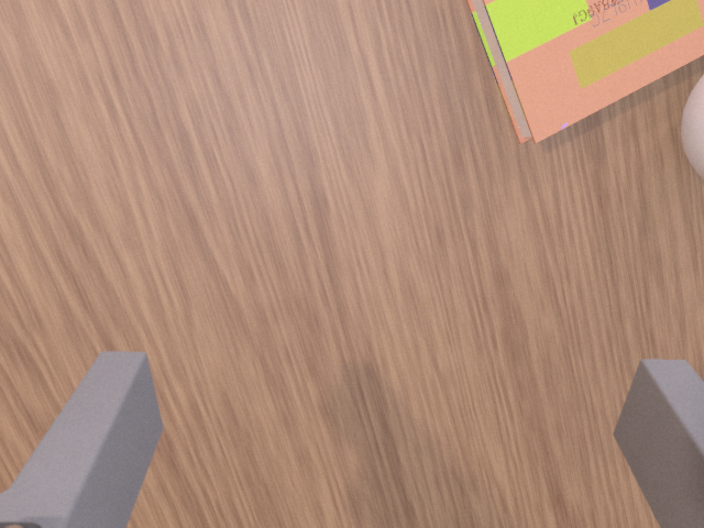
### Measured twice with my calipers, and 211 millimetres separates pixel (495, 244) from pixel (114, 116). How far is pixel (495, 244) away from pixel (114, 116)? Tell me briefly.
The segment joining pixel (495, 244) and pixel (114, 116) has a length of 211 millimetres.

